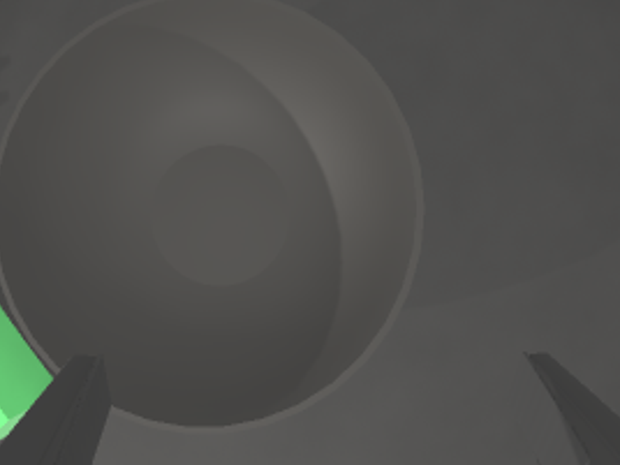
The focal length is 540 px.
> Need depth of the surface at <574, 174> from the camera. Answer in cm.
27 cm.
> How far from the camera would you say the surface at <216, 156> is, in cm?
26 cm.
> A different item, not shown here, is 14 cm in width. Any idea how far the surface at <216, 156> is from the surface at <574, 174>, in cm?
19 cm.
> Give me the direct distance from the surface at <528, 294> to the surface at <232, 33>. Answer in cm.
20 cm.
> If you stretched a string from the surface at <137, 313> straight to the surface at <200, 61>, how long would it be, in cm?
12 cm.
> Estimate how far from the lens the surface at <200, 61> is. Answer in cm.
24 cm.
